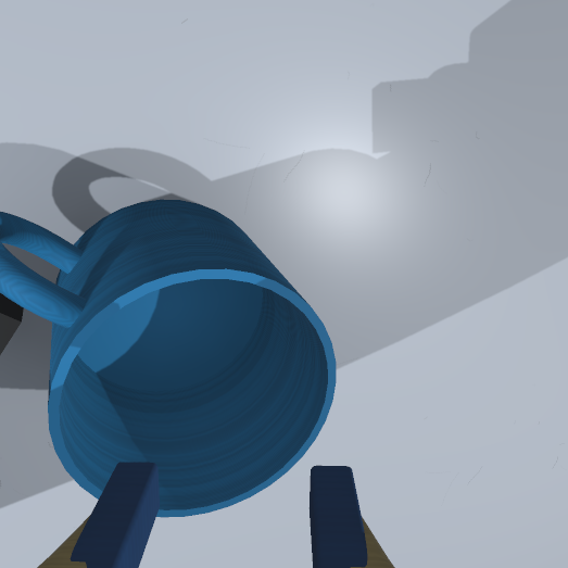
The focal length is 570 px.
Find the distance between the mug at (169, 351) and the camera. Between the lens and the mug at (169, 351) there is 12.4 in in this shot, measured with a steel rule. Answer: 12.4 in.
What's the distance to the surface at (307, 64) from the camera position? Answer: 11.2 in.
